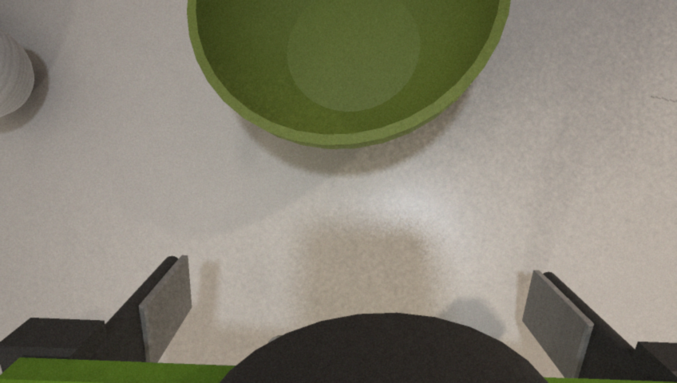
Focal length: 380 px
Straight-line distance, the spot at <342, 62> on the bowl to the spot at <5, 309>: 17 cm.
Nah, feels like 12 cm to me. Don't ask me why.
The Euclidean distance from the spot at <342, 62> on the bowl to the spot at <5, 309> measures 17 cm.
